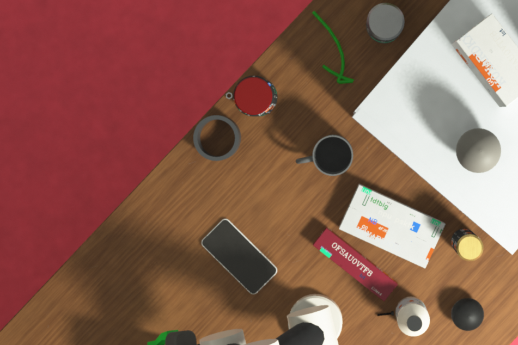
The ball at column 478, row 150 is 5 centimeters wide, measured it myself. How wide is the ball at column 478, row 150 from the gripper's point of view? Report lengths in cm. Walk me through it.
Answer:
Actual size = 5.0 cm (as stated)
So the width is 5.0 cm.
